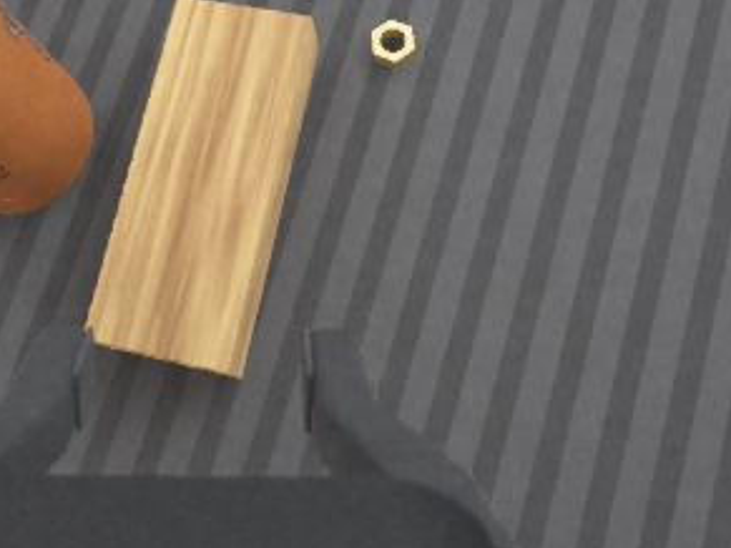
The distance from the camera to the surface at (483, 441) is 11 in.
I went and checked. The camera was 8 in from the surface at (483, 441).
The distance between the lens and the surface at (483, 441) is 8 in.
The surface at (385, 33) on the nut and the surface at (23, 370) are 5 in apart.
